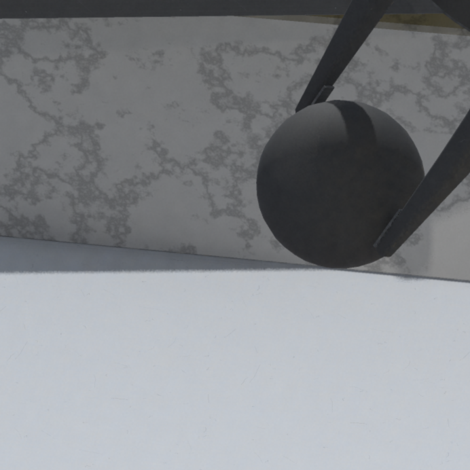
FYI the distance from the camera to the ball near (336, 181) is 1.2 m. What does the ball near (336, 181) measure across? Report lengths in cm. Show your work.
Depth = 120.0 cm (your figure)
Opposite edges: (266, 146), (395, 212)
Apparent size = sqrt((395 - 266)**2 + (212 - 146)**2) = 145 px
Focal length ~ 3720 px
Actual size = depth * apparent size / focal length = 120.0 * 145 / 3720 = 4.7 cm
